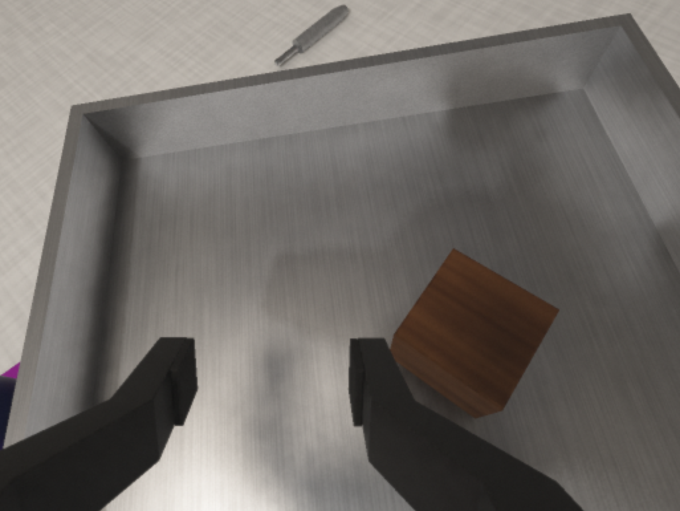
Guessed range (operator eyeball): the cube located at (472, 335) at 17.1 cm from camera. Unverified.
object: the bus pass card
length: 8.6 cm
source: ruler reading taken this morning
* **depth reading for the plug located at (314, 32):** 25.3 cm.
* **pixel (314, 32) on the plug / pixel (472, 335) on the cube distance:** 20 cm.
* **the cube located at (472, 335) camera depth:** 14.5 cm.
